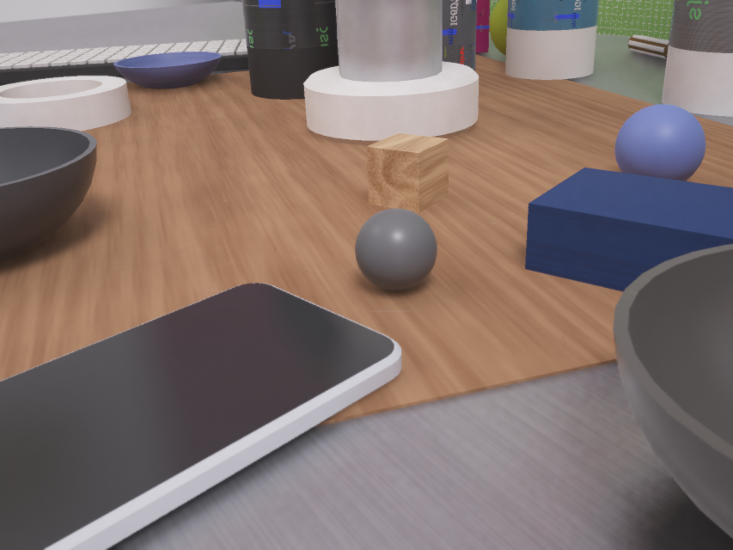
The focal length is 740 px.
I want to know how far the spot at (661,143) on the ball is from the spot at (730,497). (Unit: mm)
246
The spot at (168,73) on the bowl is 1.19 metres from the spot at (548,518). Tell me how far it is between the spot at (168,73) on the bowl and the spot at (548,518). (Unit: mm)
1190
